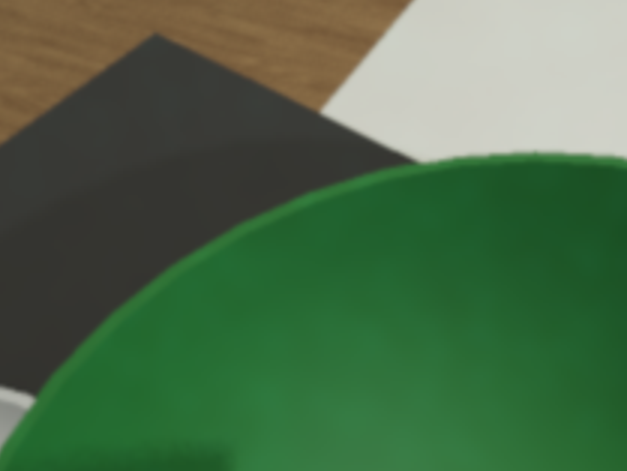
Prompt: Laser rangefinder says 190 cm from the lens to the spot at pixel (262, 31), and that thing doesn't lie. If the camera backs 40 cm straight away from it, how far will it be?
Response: 230 cm

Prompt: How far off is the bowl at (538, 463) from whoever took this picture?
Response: 28.2 cm

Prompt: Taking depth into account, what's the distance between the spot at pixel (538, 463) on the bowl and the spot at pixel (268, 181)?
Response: 15.6 cm

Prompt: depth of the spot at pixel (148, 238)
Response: 38.9 cm

